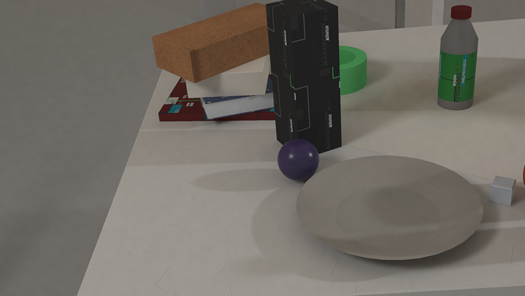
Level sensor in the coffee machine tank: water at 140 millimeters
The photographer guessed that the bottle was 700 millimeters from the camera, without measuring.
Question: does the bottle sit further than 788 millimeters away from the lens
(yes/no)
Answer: Yes.

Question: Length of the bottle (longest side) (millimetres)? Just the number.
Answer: 163

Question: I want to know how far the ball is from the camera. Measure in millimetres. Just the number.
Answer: 834

